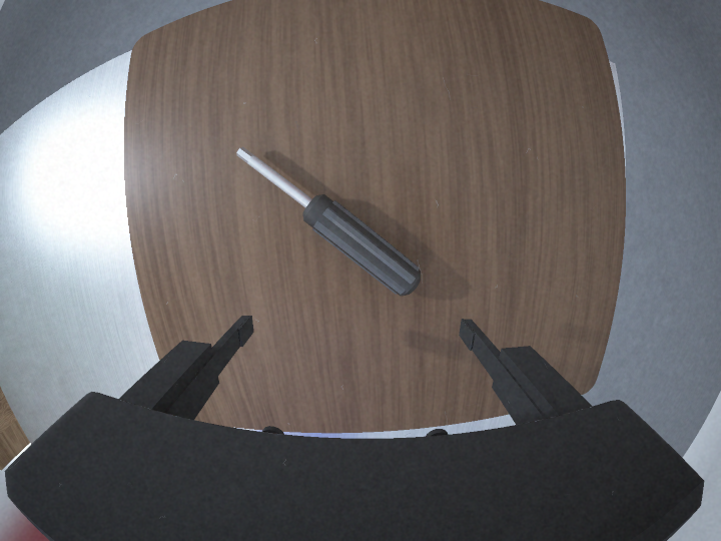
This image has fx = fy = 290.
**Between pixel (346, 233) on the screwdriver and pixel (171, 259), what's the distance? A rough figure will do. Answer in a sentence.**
The distance from pixel (346, 233) on the screwdriver to pixel (171, 259) is 0.13 m.

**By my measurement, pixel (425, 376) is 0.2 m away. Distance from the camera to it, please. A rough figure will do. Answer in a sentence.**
The camera is separated from pixel (425, 376) by 0.2 m.

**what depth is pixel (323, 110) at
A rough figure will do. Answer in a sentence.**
Pixel (323, 110) sits 0.16 m from the camera.

